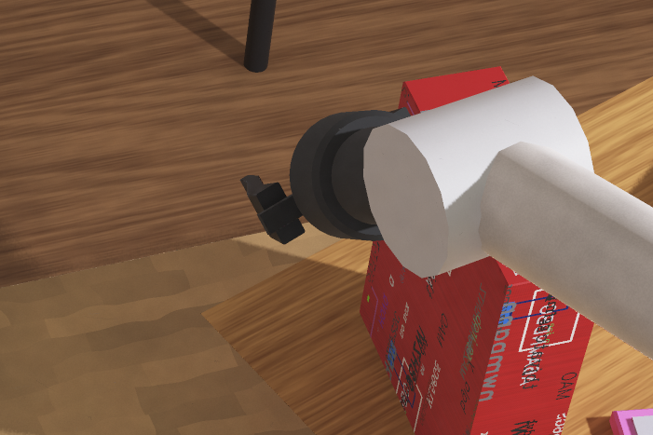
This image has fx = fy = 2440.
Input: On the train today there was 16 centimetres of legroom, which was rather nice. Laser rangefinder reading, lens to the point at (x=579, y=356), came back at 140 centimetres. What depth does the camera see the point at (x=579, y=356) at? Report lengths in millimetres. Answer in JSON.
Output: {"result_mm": 1400}
